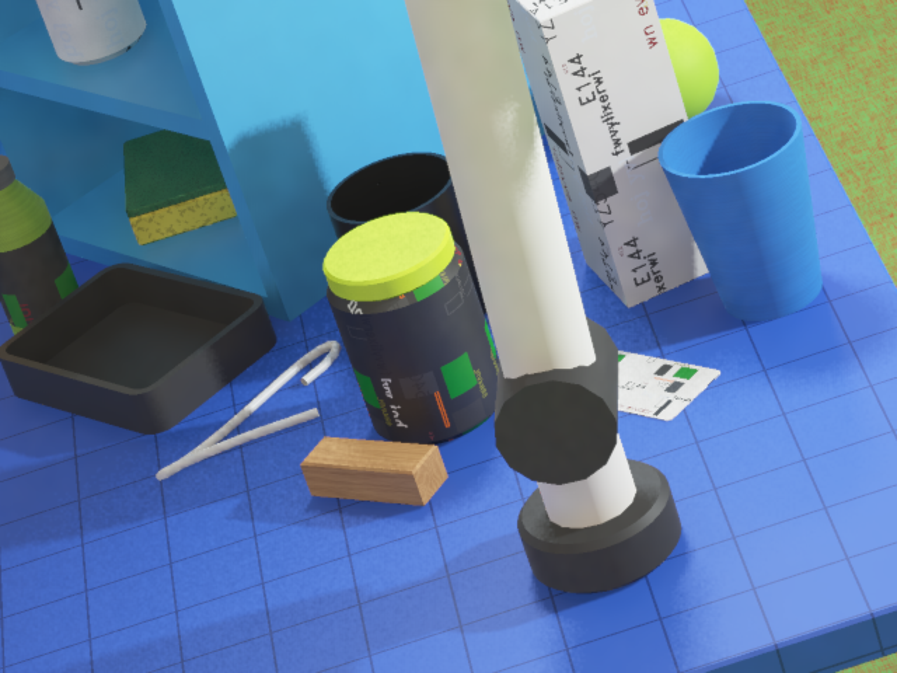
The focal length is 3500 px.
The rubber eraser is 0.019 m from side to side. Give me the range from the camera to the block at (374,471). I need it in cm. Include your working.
Real size ≈ 3.7 cm
Edges: (371, 501), (376, 441)
Size in the image = sqrt((376 - 371)^2 + (501 - 441)^2) = 60 px
Distance from the camera = focal length * real size / size in the image = 3500 * 3.7 / 60 = 215.8 cm
